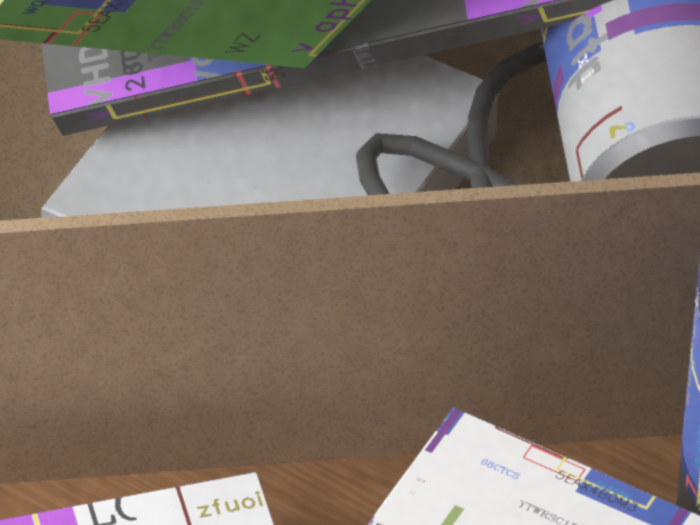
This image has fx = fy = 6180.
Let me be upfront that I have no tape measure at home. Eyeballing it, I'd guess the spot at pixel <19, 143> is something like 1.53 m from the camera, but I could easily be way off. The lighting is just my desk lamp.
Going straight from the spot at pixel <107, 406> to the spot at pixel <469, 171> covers 0.15 m.
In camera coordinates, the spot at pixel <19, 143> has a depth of 2.08 m.
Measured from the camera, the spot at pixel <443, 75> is 2.07 m away.
